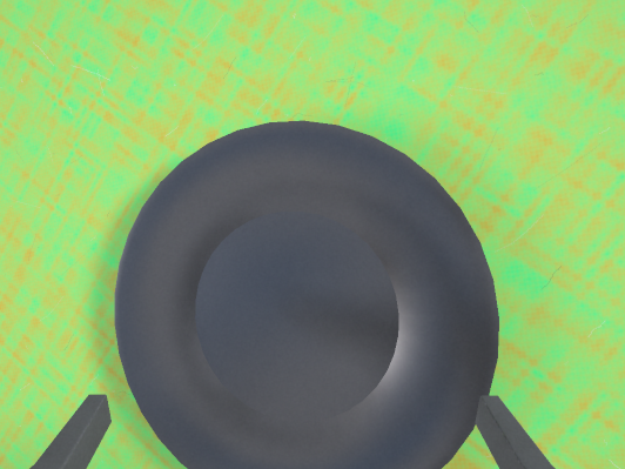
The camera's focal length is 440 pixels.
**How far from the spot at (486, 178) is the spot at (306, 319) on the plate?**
Approx. 94 millimetres

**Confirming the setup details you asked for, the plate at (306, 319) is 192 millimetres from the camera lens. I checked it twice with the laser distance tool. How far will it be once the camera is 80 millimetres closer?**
112 millimetres

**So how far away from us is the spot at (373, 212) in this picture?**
Approx. 180 millimetres

